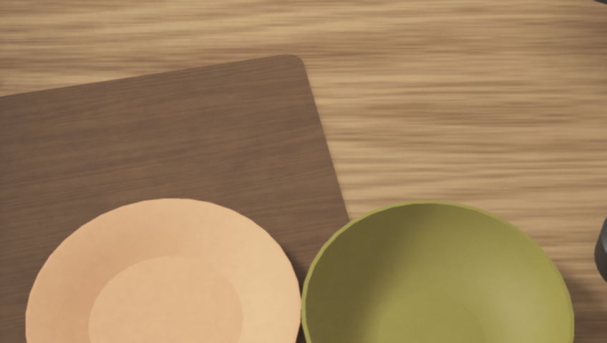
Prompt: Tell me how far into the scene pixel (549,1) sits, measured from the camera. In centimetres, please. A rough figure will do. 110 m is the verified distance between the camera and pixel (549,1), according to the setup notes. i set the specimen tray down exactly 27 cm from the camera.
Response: I think there's been a mix-up: it looks like 109 cm, not 110 m.

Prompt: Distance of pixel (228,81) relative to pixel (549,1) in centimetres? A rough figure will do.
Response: 32 cm

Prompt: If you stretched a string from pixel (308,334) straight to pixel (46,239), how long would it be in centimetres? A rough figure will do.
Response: 24 cm

